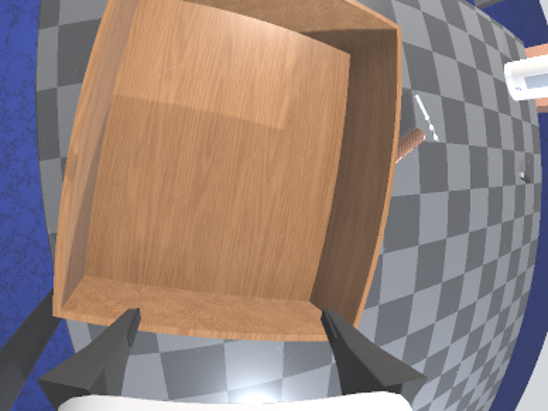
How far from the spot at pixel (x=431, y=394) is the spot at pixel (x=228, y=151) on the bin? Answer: 489 mm
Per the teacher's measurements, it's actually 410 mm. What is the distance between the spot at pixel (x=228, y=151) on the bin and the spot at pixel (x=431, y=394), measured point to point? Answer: 410 mm
